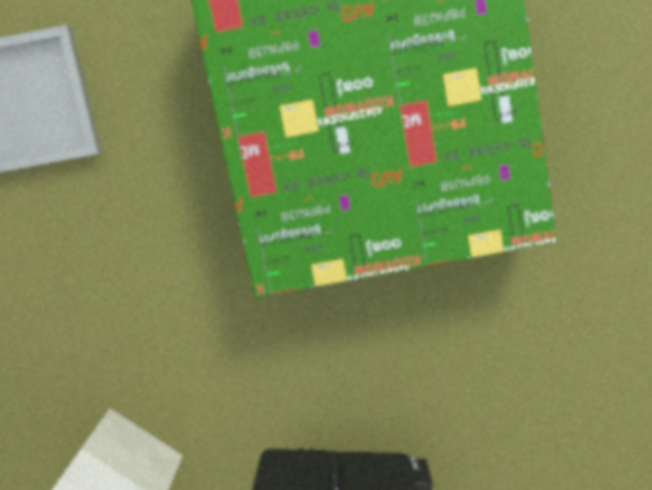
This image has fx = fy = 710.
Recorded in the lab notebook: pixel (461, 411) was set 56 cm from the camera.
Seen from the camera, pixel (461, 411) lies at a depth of 56 cm.
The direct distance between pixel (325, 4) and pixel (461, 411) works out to 32 cm.
